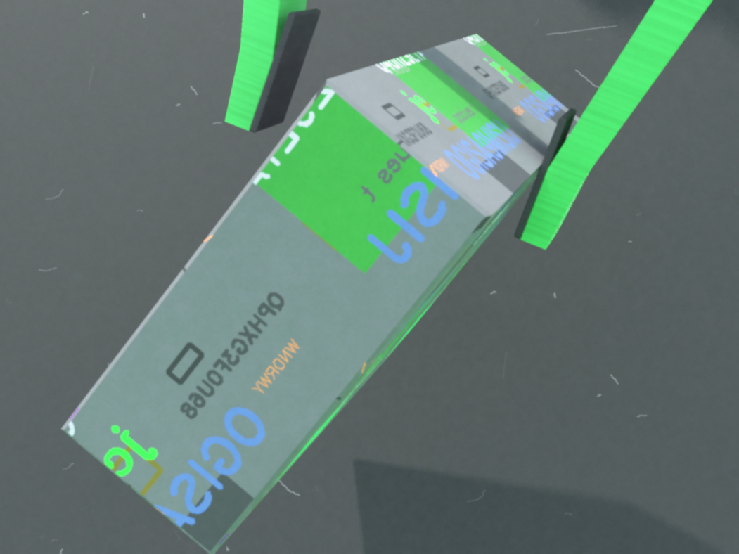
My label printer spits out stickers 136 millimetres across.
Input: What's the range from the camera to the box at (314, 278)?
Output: 301 millimetres
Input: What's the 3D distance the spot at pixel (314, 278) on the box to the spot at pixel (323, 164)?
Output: 22 millimetres
